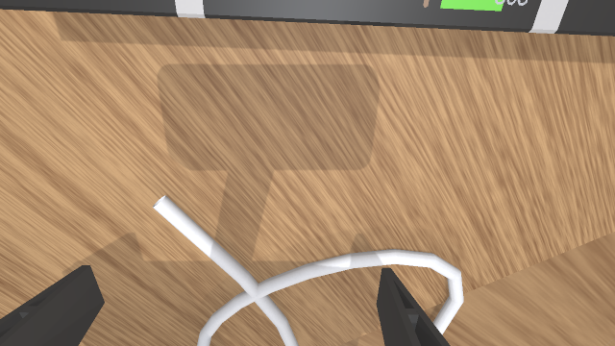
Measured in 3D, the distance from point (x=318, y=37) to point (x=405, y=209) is 79 mm.
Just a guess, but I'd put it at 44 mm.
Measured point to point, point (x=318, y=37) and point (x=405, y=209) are 79 mm apart.
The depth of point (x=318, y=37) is 100 mm.
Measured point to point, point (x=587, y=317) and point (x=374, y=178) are 160 mm apart.
